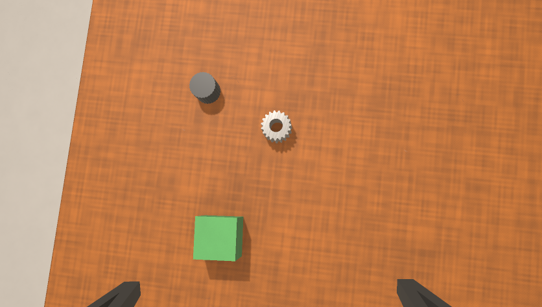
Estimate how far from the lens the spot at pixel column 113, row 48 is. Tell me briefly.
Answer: Estimated at 18.1 in.
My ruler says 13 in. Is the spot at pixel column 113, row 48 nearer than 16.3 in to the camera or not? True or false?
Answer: True.
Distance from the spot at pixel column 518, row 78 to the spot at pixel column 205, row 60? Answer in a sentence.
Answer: It comes to 8.6 in.
